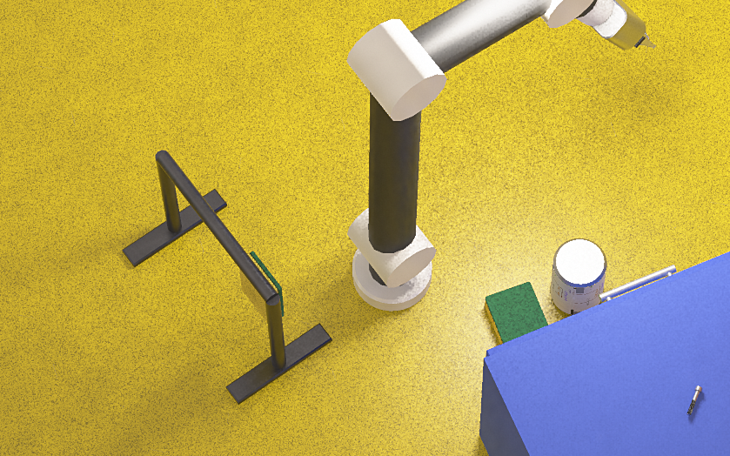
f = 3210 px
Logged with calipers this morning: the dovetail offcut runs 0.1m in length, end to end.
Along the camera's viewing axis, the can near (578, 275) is 4.4m out.
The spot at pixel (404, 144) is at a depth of 4.06m.
